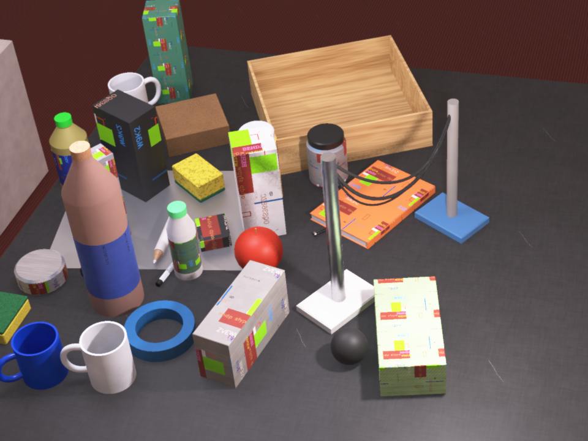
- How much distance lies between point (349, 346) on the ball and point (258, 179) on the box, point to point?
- 1.1 ft
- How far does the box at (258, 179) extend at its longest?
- 0.6 ft
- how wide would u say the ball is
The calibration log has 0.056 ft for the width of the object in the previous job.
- 0.2 ft
